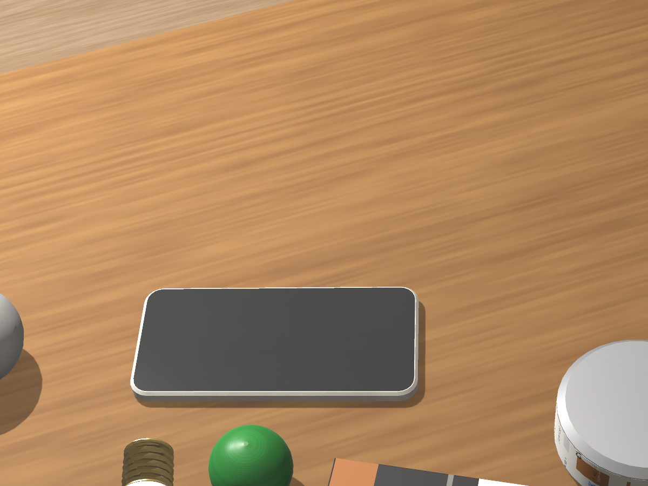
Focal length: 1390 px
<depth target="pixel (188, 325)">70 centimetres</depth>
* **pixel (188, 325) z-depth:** 70 centimetres
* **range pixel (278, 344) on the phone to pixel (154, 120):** 19.2 centimetres
